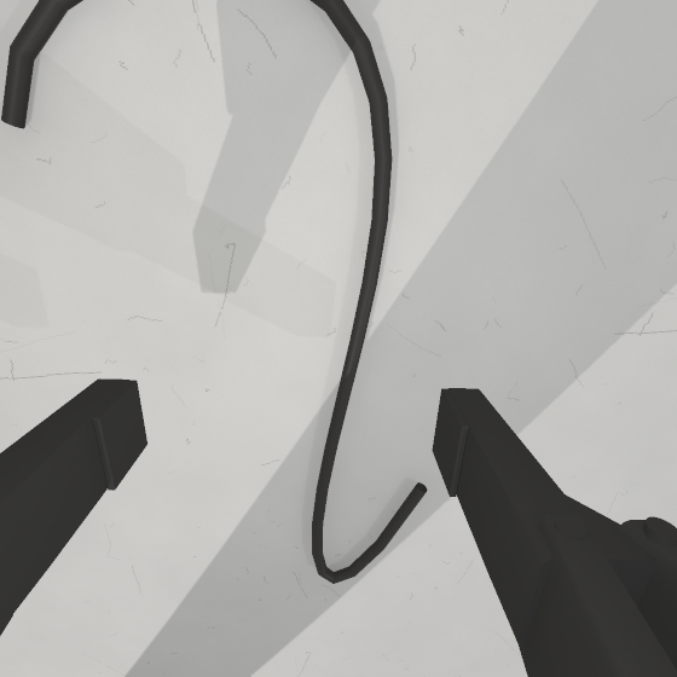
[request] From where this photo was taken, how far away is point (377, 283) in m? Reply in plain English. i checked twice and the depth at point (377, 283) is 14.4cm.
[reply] That's given as 0.144m.
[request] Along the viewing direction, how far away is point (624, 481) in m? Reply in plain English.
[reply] Depth: 0.186m.
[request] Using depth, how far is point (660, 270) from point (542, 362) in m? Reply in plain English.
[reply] 0.052m
